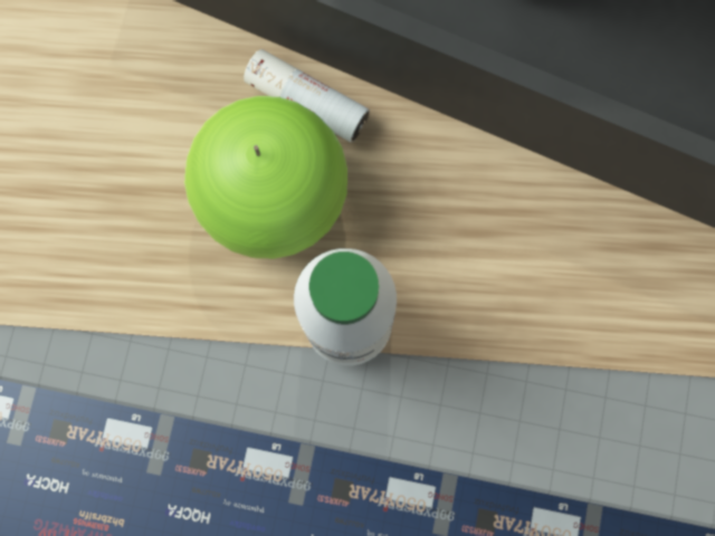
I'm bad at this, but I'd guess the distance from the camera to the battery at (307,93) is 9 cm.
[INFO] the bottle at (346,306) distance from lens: 38.5 cm.
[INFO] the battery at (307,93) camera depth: 49.9 cm.
